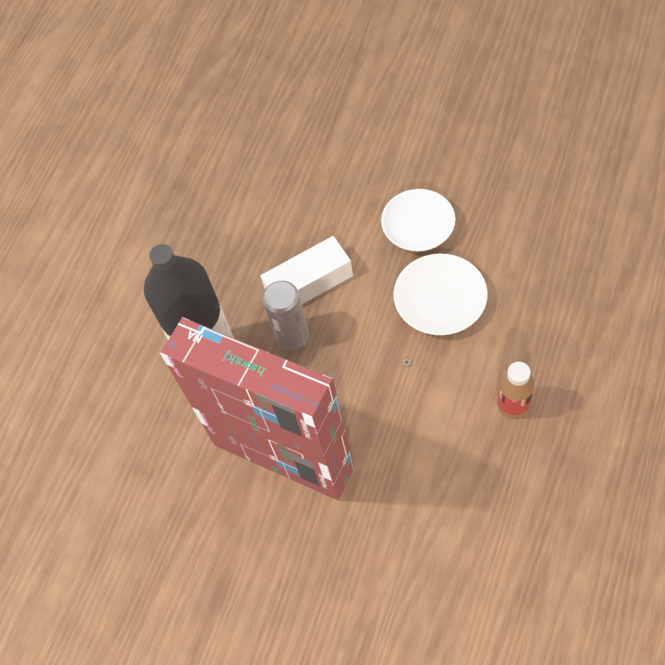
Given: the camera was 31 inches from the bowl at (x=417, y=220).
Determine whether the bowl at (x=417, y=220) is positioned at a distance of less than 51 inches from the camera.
Yes.

